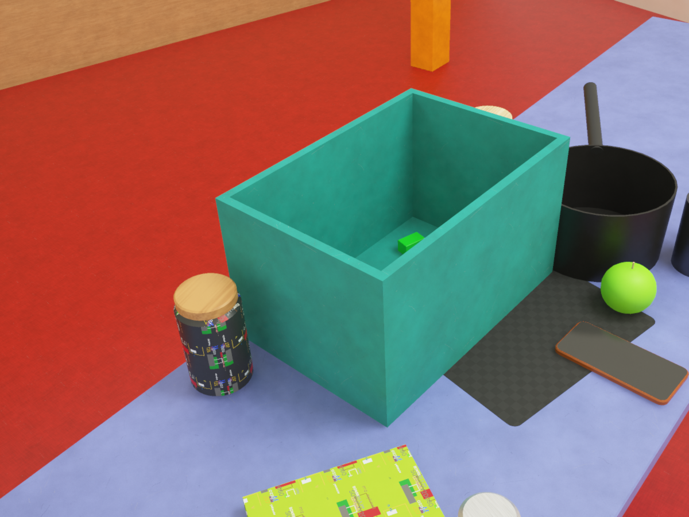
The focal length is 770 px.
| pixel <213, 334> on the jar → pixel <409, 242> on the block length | 384 mm |
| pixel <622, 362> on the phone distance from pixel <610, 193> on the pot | 358 mm |
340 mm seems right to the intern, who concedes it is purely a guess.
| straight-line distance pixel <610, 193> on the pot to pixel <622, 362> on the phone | 358 mm |
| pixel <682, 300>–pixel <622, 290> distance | 116 mm |
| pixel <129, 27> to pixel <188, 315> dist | 3706 mm |
